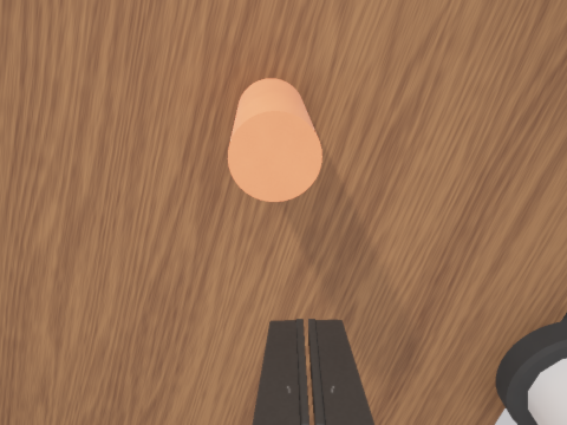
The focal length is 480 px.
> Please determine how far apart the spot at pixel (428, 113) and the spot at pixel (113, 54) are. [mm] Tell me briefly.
roughly 176 mm
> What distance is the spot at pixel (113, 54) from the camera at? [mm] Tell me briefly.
256 mm or so.
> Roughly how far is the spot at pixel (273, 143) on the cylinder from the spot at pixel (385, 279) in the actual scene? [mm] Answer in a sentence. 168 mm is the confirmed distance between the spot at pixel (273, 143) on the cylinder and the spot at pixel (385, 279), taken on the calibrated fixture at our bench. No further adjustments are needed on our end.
It comes to 168 mm.
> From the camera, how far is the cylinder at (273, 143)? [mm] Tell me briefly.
196 mm from the camera.
